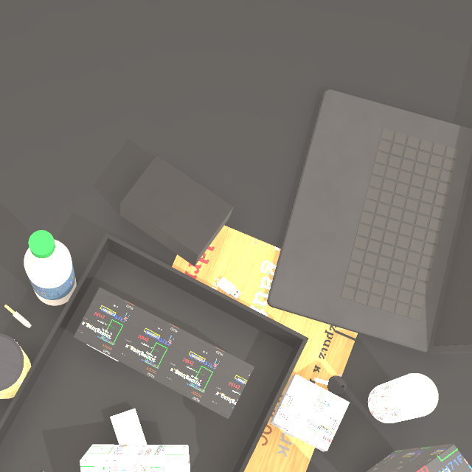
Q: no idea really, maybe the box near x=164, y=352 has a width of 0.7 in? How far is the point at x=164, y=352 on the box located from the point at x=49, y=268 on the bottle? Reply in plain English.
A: They're about 7.2 in apart.
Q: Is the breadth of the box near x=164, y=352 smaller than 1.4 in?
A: no
